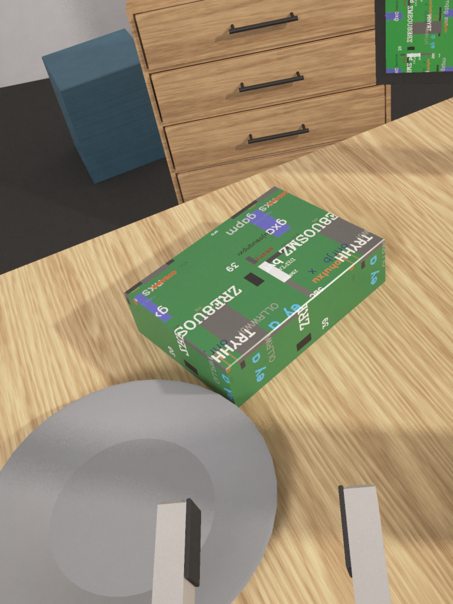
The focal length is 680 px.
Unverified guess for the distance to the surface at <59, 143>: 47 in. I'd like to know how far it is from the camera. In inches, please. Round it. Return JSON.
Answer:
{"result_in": 107}
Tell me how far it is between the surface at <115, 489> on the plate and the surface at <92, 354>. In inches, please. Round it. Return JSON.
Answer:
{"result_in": 6}
